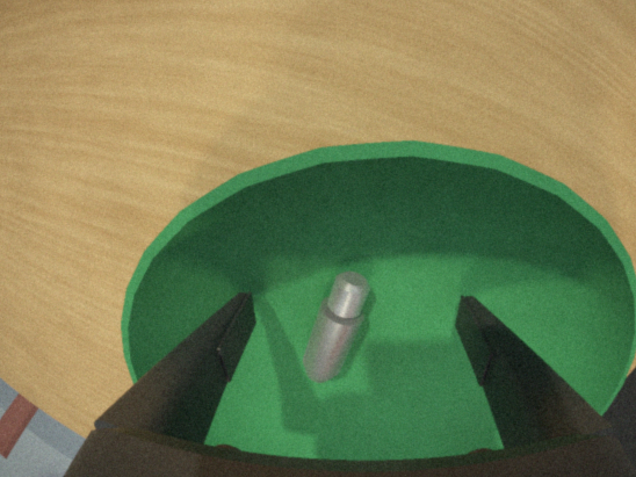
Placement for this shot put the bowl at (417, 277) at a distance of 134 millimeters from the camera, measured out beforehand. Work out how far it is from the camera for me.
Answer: 134 millimeters
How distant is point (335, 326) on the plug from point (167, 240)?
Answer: approx. 74 millimeters
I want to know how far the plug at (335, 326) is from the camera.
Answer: approx. 126 millimeters
